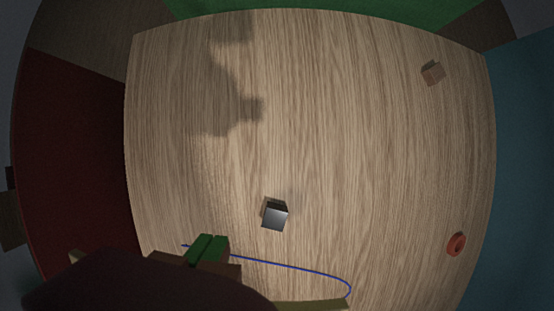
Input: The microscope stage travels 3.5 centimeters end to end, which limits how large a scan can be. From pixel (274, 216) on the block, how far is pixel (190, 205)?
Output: Approx. 13.9 centimeters
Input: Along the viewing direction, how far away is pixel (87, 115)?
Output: Approx. 37 centimeters
